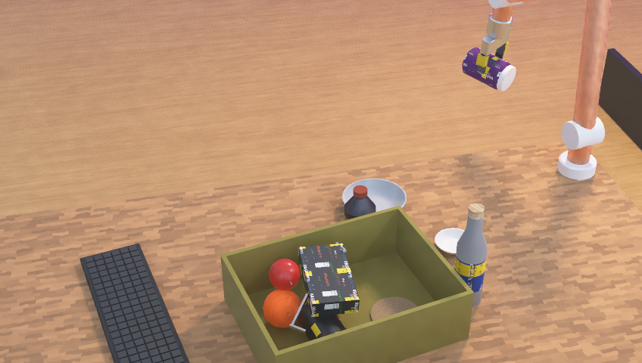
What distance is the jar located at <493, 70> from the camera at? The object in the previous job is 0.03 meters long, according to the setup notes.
2.49 meters
